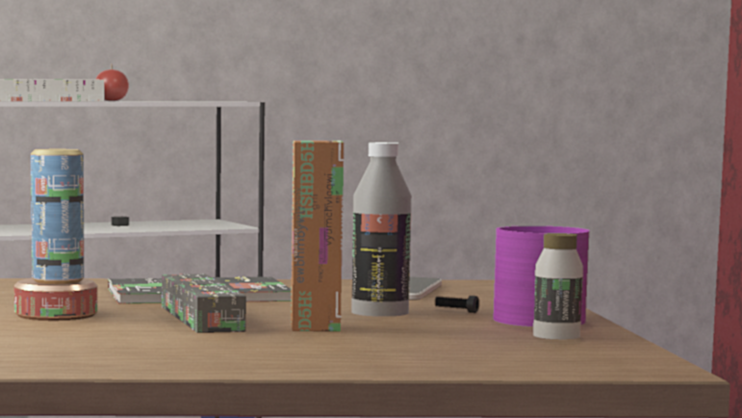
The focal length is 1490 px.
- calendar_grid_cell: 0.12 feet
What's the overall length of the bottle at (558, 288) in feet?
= 0.3
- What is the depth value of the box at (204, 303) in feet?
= 4.6
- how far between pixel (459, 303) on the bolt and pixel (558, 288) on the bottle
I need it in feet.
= 0.6
